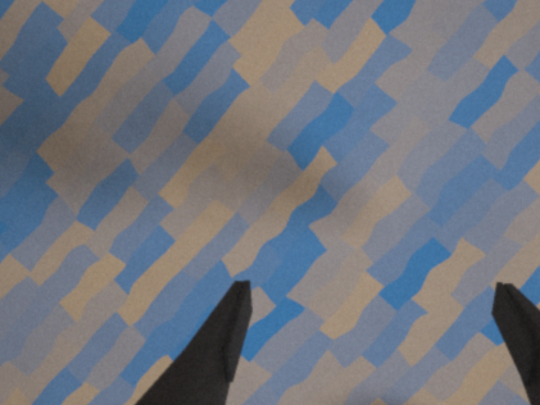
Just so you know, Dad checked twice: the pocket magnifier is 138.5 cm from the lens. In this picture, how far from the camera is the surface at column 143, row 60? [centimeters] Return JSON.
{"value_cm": 19.1}
